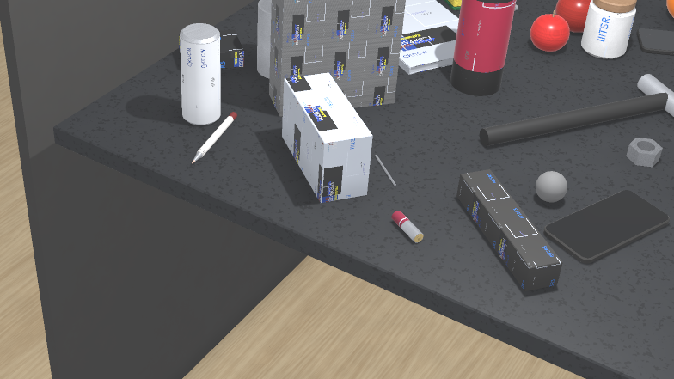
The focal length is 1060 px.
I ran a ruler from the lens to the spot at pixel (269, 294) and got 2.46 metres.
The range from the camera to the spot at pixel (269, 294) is 2.46 metres.
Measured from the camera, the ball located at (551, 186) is 1.4 metres away.
